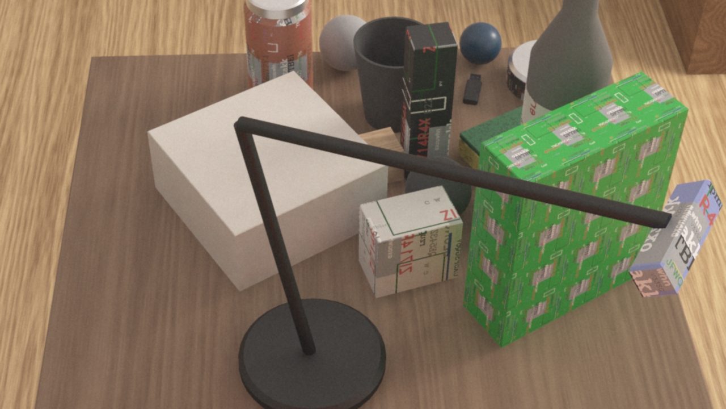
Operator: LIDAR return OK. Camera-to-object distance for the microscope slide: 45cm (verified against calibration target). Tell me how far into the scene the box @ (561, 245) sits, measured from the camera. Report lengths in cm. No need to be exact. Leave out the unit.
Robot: 108
